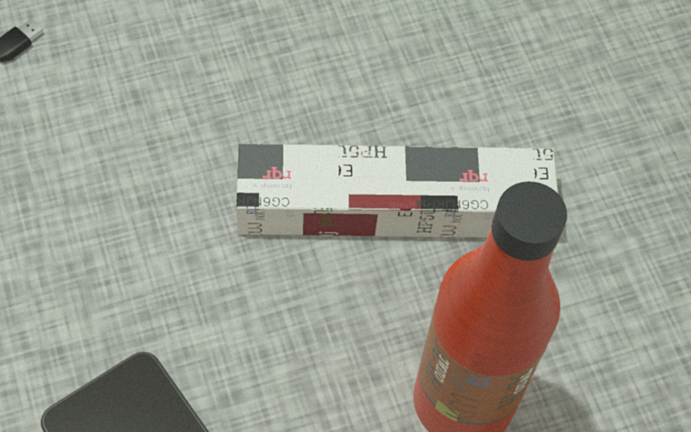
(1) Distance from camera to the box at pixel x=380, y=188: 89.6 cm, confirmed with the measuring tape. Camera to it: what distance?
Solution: 89.6 cm.
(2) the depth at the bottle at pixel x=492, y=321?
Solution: Around 69.5 cm.
